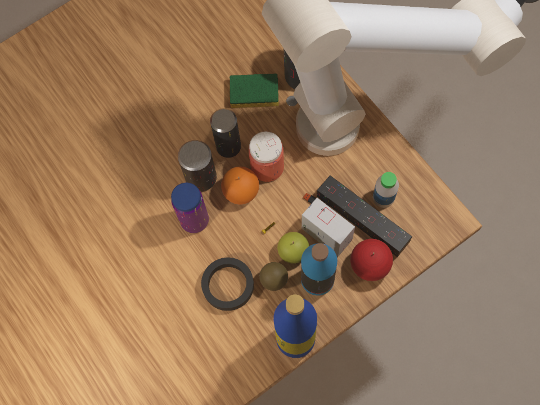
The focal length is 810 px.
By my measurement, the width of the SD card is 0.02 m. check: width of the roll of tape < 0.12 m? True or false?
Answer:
True
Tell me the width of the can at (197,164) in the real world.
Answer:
0.06 m
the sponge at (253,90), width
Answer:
0.1 m
